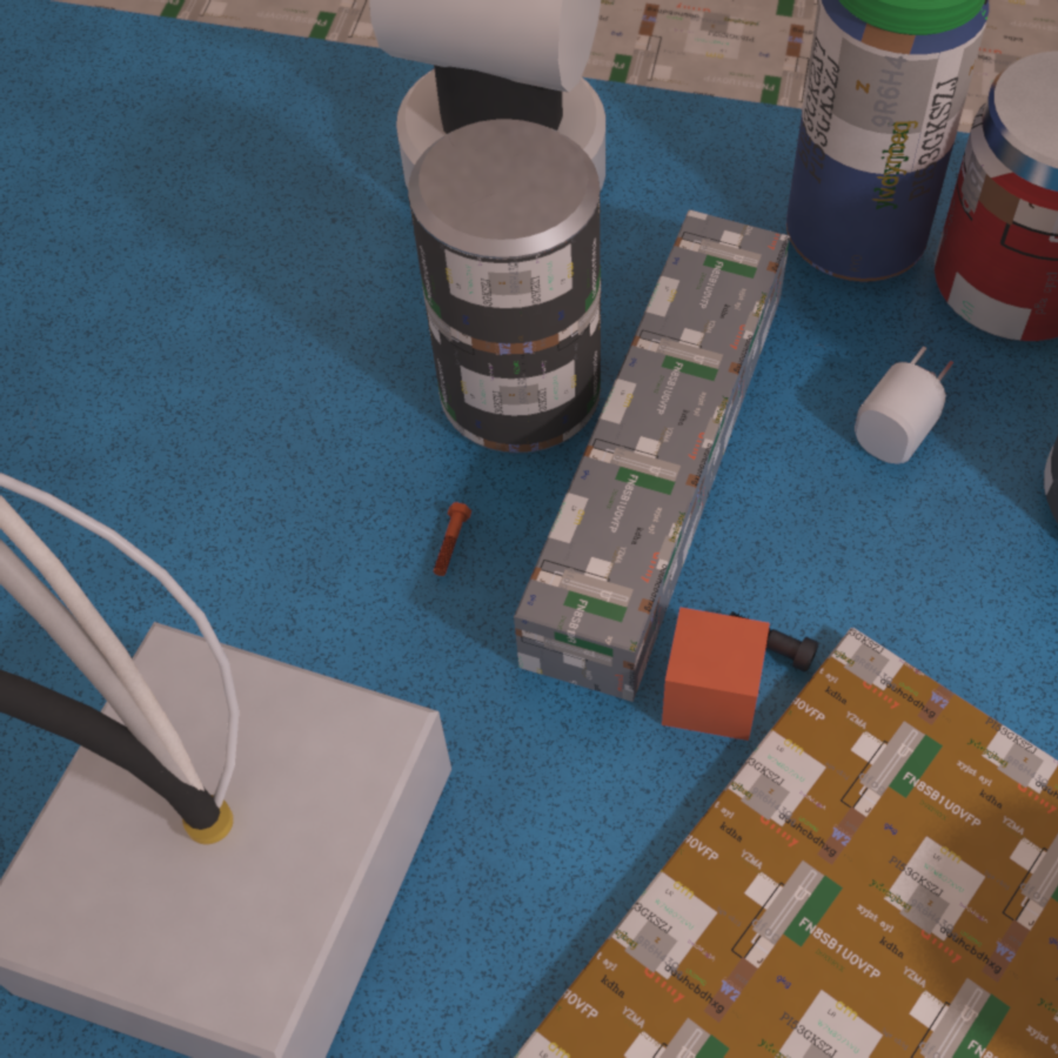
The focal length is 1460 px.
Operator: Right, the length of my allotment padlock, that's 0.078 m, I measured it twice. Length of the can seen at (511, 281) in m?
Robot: 0.131 m
